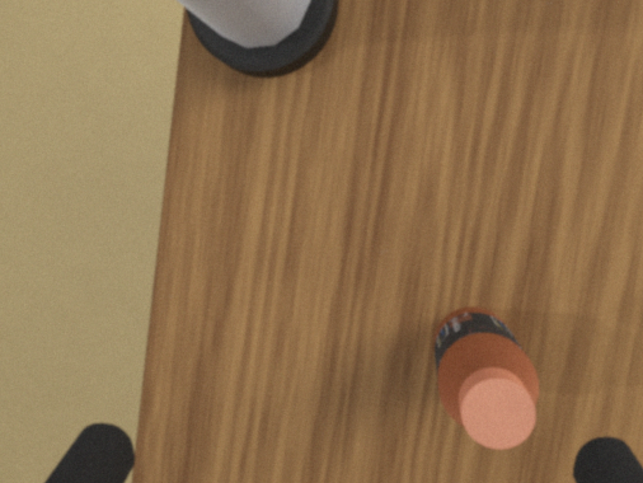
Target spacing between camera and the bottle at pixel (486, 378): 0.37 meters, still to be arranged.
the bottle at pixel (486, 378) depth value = 0.203 meters
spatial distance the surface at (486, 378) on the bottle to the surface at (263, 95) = 0.208 meters
